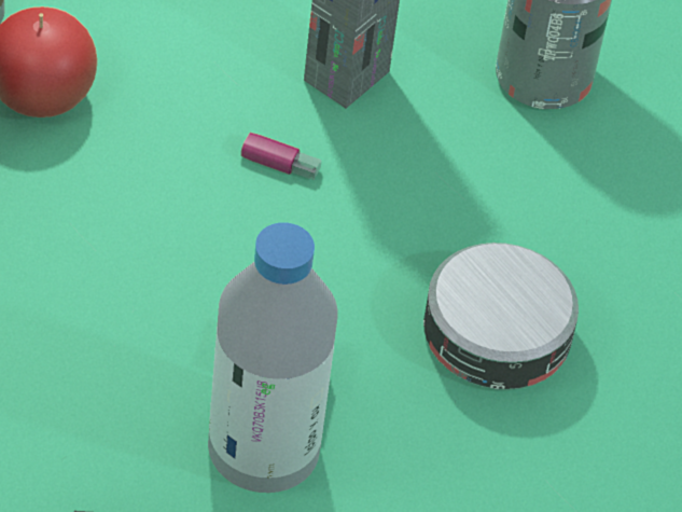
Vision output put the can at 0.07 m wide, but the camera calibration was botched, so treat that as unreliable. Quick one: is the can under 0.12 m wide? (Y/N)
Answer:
Y
